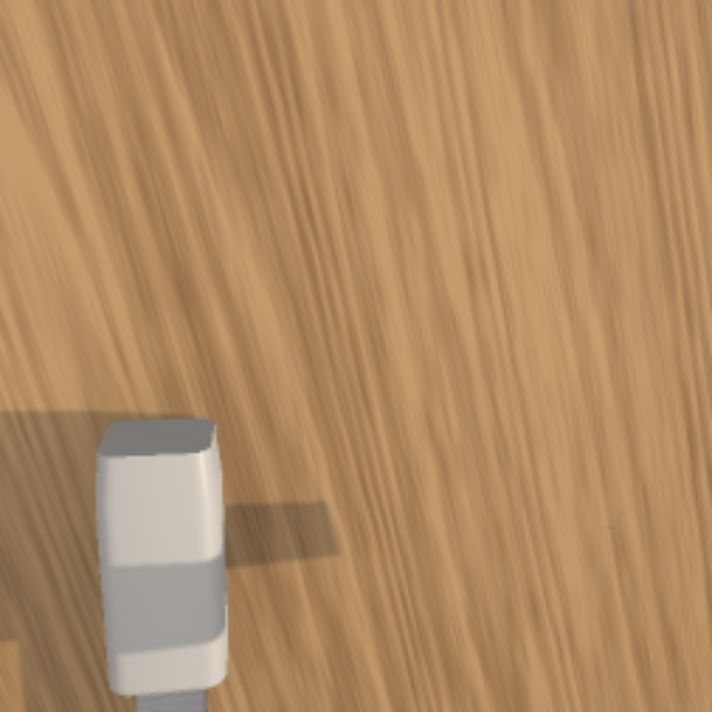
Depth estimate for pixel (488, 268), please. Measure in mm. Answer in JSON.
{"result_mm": 122}
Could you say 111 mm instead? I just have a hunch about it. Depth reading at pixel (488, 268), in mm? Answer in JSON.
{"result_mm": 122}
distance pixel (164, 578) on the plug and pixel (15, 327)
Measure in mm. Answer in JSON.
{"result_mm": 34}
